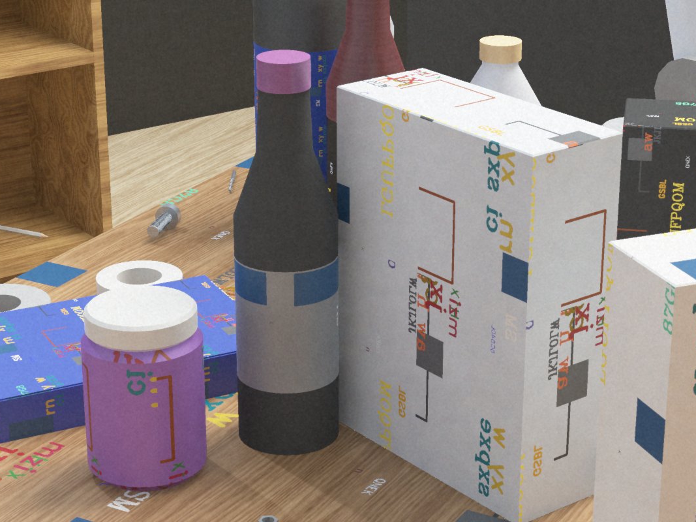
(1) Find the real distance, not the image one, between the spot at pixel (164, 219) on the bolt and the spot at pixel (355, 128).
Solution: 407 mm
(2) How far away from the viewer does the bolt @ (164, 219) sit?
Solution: 1368 mm
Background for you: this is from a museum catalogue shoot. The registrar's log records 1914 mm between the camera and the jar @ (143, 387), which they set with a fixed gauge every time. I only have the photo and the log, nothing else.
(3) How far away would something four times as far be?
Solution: 7656 mm
